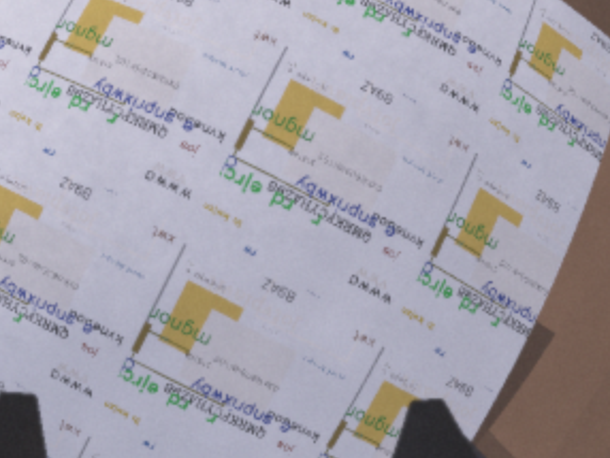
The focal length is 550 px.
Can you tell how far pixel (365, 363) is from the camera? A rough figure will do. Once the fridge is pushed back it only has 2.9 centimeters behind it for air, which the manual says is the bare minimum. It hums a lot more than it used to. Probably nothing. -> around 16 centimeters
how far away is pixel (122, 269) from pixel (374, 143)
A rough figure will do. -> around 8 centimeters
